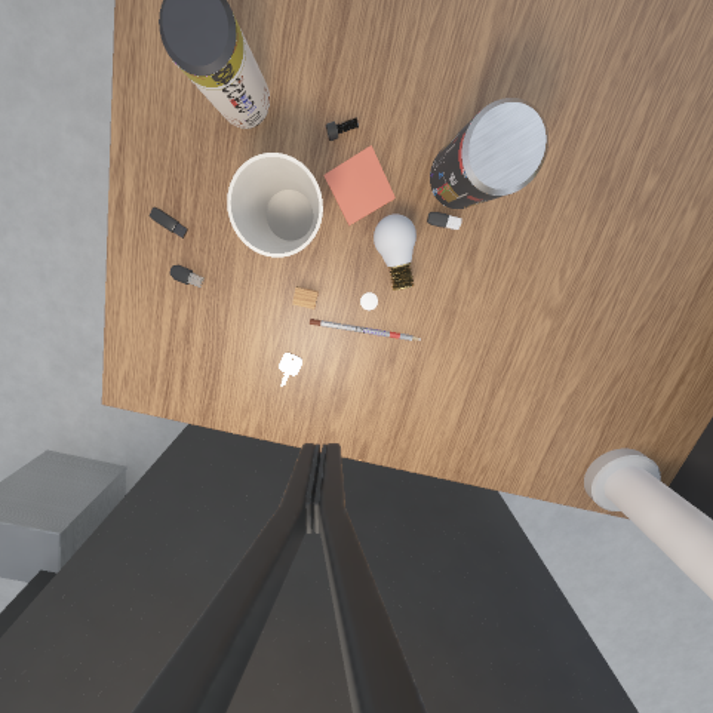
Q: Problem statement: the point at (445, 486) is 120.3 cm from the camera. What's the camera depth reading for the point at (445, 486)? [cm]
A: 120.3 centimeters
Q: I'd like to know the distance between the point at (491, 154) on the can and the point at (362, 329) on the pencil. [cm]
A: approx. 28.1 centimeters
